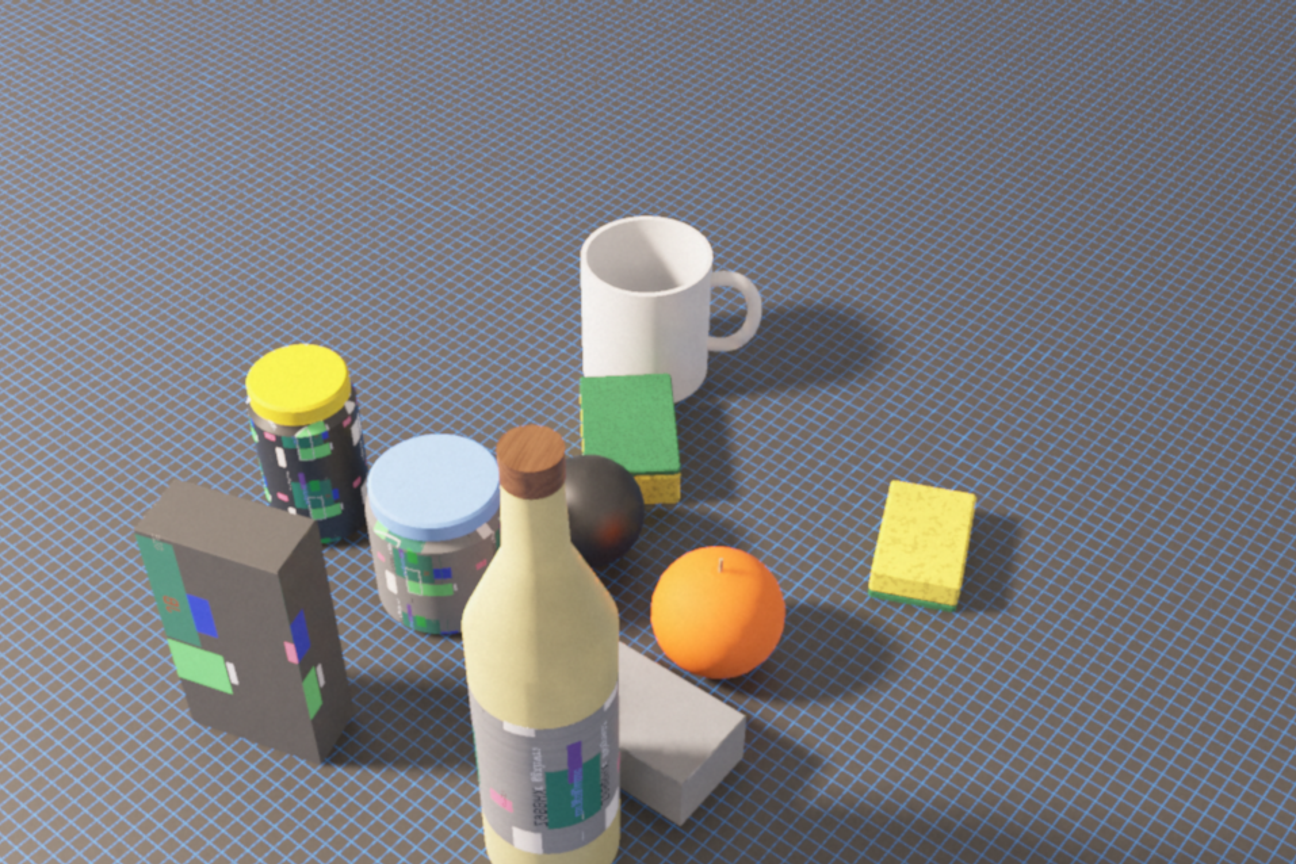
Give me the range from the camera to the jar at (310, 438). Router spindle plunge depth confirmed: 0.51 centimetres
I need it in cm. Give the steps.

Real span ~ 6.6 cm
Opposite edges: (258, 454), (361, 433)
Span in the image = sqrt((361 - 258)**2 + (454 - 433)**2) = 105 px
Focal length ~ 1660 px
Depth = focal length * real span / span in the image = 1660 * 6.6 / 105 = 104.3 cm
